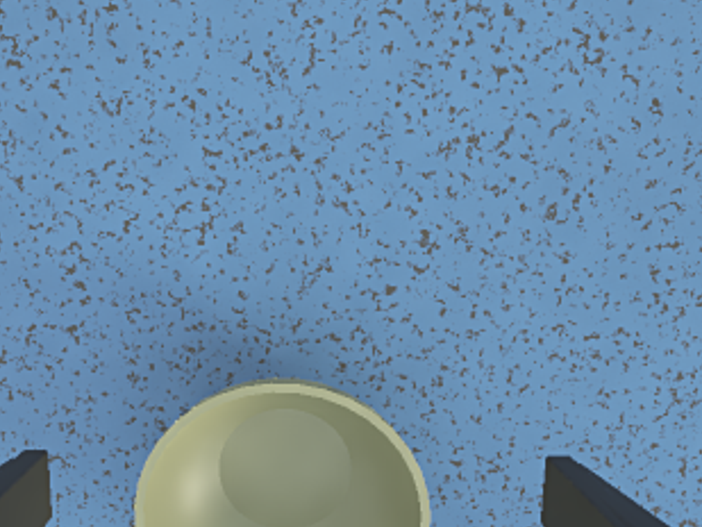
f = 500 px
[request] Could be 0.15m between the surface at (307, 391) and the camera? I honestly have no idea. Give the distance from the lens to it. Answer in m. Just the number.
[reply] 0.153
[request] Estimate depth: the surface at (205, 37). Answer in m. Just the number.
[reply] 0.165
